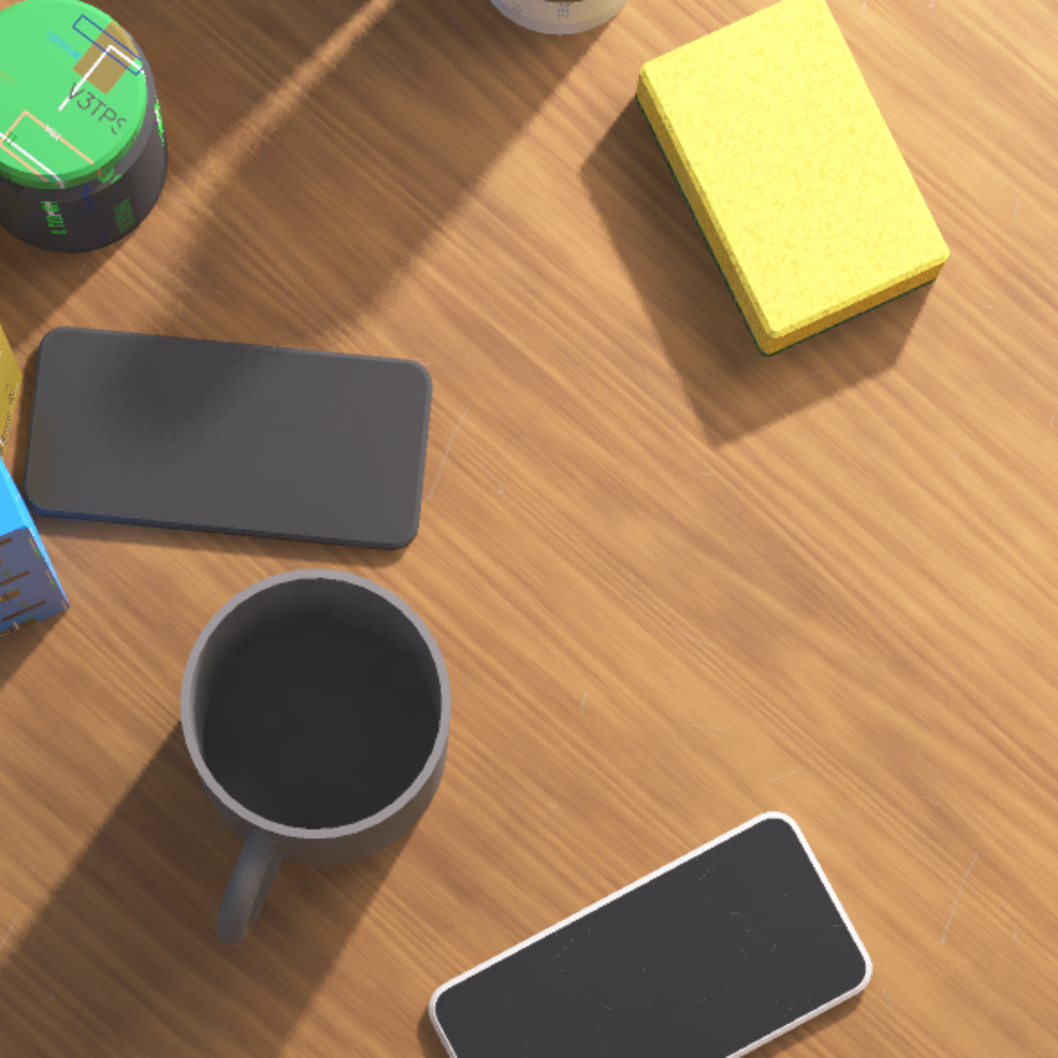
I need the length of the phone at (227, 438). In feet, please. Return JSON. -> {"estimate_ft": 0.5}
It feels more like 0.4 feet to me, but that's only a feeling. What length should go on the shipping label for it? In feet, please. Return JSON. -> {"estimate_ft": 0.5}
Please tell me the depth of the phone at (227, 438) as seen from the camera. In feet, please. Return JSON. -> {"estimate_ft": 5.4}
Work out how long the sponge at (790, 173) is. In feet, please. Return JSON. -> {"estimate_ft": 0.4}
